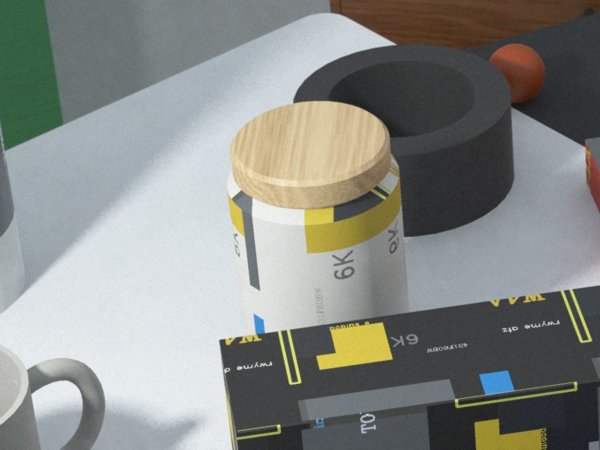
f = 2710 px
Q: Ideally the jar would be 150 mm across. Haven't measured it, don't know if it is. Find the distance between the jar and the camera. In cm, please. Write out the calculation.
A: Actual size: about 7.7 cm
Endpoints: (231, 223), (400, 204)
Size in the image = sqrt((400 - 231)^2 + (223 - 204)^2) = 170 px
Depth = focal length * actual size / size in the image = 2710 * 7.7 / 170 = 122.7 cm
